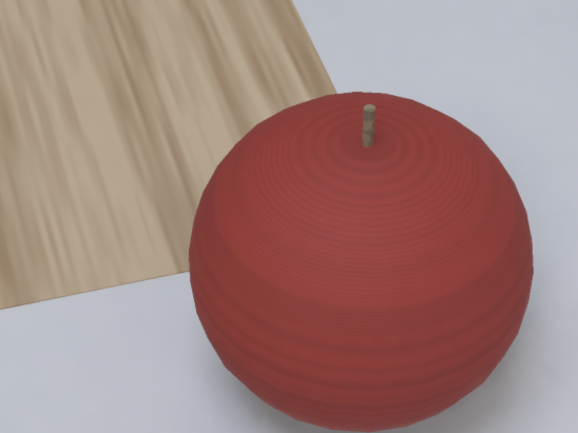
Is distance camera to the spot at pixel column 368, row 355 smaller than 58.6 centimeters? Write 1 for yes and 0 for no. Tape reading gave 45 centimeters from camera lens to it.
1

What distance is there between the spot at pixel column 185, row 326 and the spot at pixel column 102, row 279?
3.4 centimeters

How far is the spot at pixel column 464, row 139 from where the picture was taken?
47.4 centimeters

